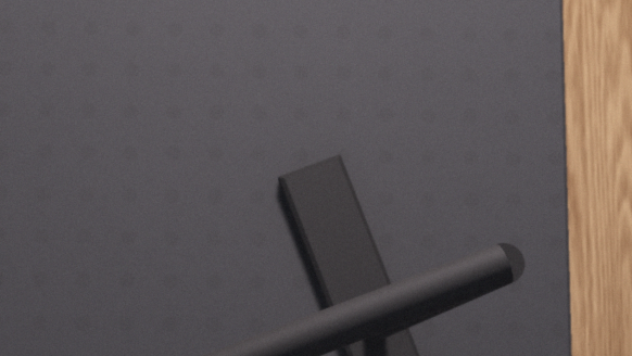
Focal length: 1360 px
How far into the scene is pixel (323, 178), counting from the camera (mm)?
About 616 mm.
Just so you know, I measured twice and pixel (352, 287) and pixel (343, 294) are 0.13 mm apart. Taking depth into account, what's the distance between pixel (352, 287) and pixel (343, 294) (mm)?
About 5 mm, going by the photo. Is 0.13 mm a typo?
